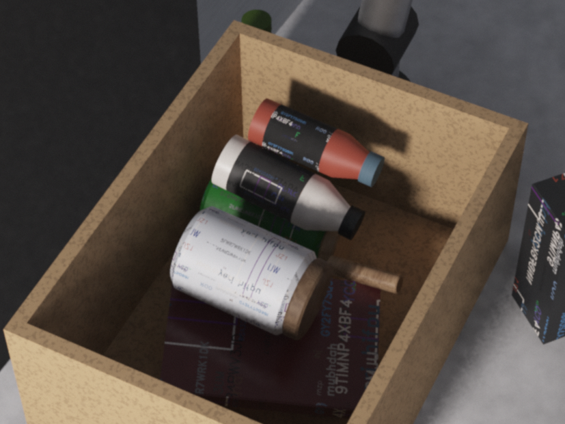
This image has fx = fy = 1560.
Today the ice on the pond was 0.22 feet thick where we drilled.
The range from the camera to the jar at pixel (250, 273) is 4.4 feet.
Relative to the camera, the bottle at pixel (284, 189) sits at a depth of 4.7 feet.
